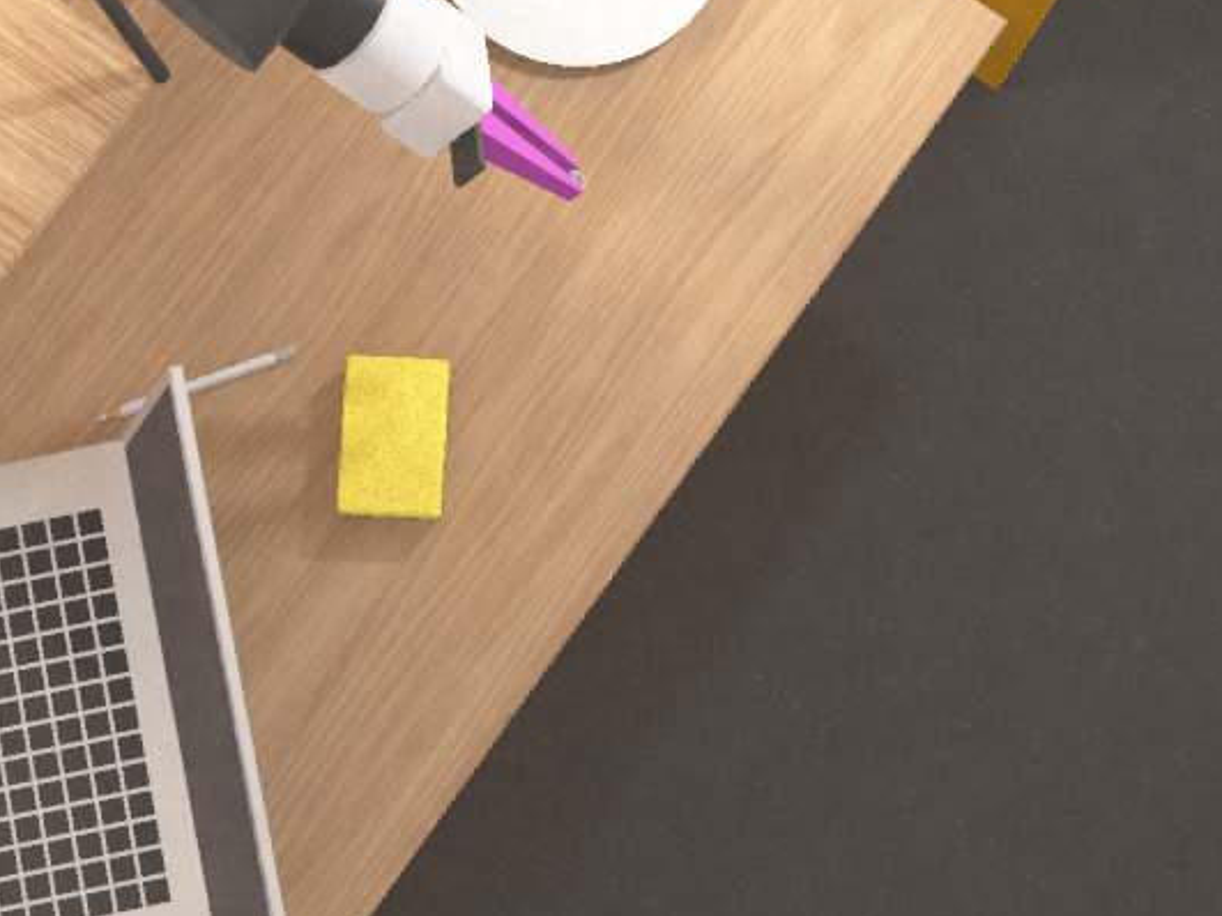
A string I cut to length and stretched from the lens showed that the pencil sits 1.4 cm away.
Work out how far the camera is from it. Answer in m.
It looks closer to 1.42 meters, so I'd double-check that 1.4 cm.
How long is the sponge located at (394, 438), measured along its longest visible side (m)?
0.11 meters
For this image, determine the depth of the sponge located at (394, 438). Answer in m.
1.39 meters
